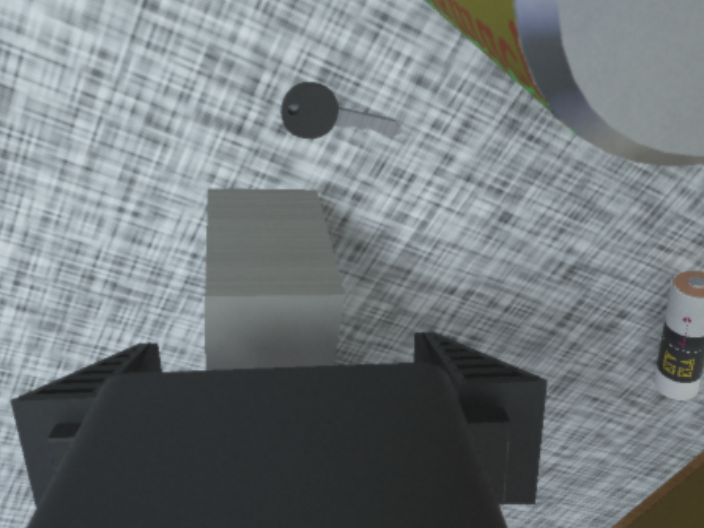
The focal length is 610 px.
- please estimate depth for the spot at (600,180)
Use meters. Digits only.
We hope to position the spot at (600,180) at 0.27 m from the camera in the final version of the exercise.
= 0.241
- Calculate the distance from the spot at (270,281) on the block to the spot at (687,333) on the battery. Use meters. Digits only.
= 0.198
